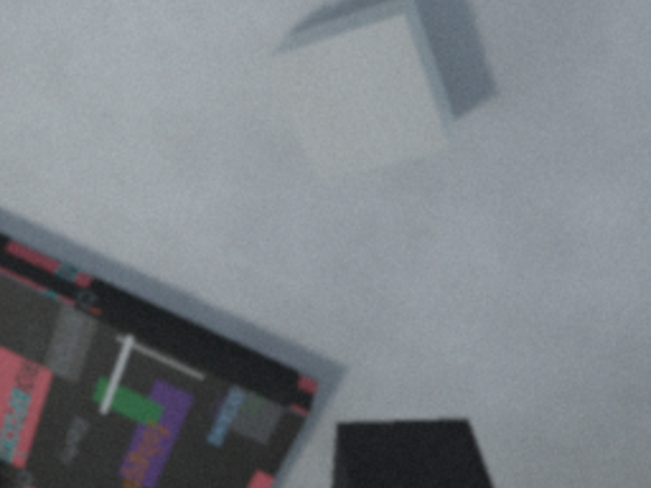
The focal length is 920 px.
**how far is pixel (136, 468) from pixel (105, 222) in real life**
2.9 inches

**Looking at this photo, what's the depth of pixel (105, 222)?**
9.2 inches

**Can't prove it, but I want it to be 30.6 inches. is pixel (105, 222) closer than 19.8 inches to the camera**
Yes

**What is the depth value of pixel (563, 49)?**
7.6 inches

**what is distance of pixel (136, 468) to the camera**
10.1 inches

